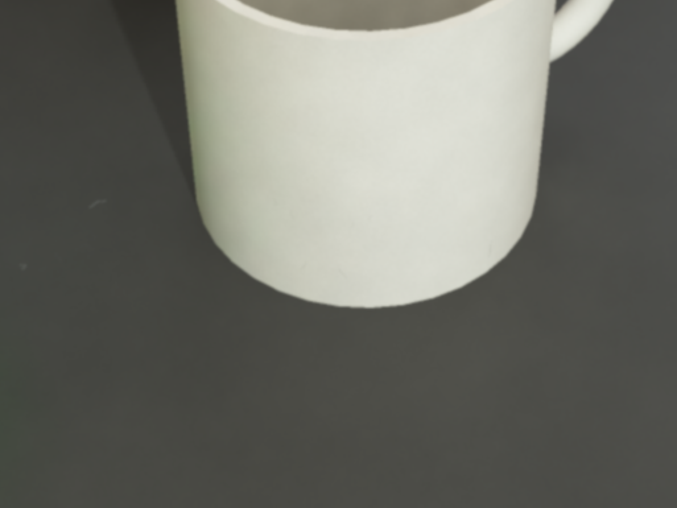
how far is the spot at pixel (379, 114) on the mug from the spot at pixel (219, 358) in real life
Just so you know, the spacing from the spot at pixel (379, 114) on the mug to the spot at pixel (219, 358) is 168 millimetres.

168 millimetres

